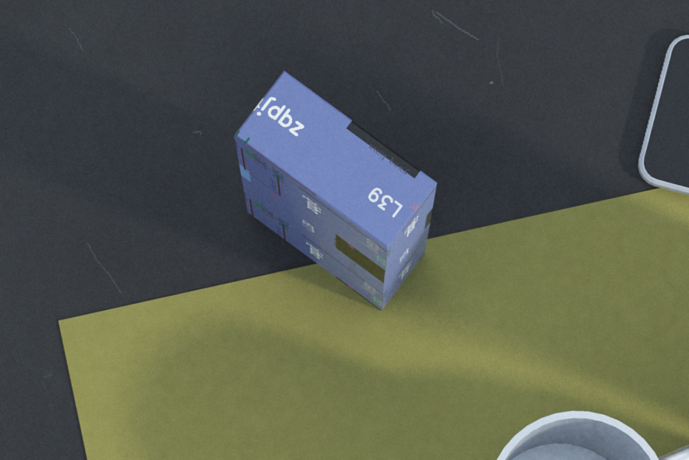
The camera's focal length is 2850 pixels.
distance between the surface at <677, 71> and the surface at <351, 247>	21.5 cm
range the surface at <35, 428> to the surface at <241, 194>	14.7 cm
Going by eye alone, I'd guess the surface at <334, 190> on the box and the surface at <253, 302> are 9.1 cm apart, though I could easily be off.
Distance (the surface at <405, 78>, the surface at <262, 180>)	15.3 cm
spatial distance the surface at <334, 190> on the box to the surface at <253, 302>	18.1 cm
